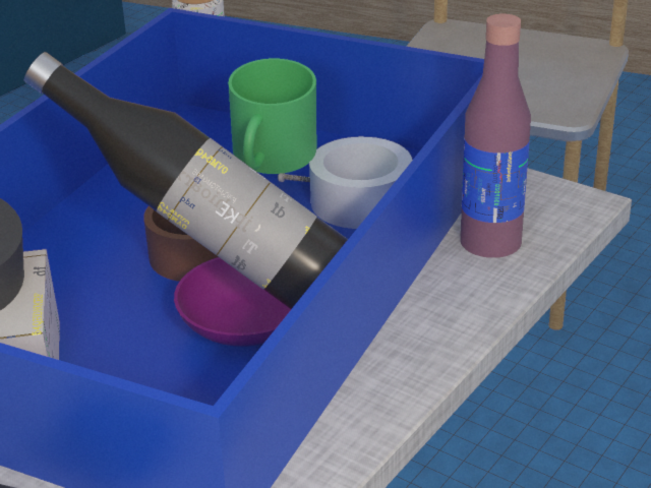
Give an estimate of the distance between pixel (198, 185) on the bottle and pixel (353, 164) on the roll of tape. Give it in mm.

326 mm

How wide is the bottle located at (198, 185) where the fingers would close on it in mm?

74 mm

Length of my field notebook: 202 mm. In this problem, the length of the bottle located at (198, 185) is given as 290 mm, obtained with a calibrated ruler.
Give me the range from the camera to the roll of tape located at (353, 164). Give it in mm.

1265 mm

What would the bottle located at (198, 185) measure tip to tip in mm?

290 mm

